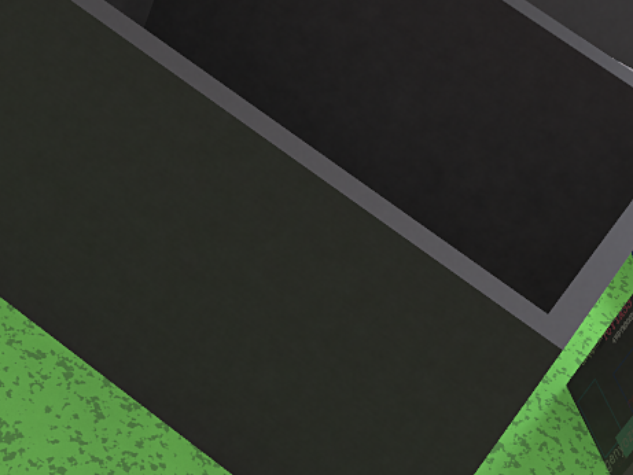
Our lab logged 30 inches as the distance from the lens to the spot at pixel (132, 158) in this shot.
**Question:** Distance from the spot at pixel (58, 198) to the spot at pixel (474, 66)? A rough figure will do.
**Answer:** Approximately 11 inches.

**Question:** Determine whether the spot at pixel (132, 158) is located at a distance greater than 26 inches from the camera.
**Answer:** Yep.

